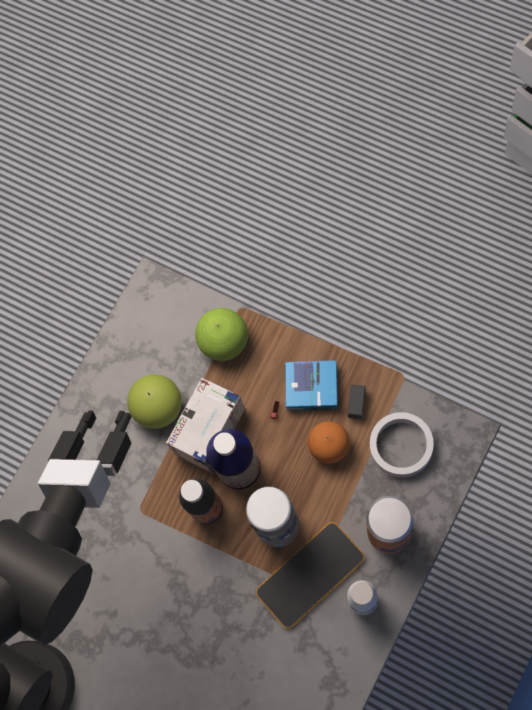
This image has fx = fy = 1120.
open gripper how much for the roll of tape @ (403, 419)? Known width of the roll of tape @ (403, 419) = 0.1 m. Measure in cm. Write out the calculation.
True size ≈ 10.0 cm (your figure)
So the width is 10.0 cm.
